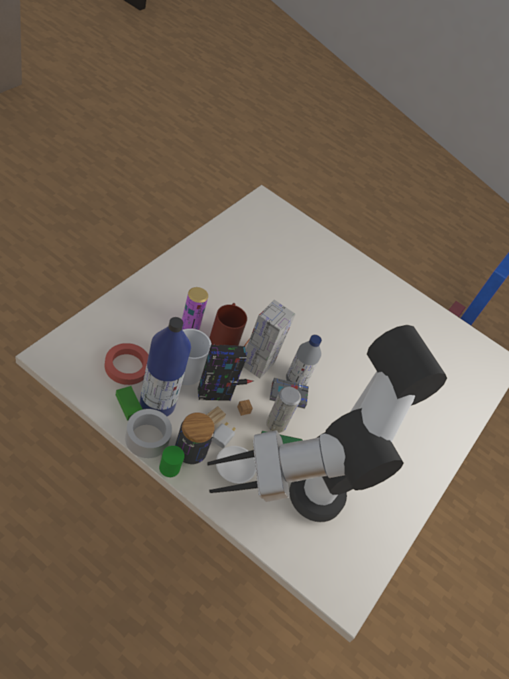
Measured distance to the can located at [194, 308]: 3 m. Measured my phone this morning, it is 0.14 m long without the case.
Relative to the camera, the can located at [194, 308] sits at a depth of 3 m.
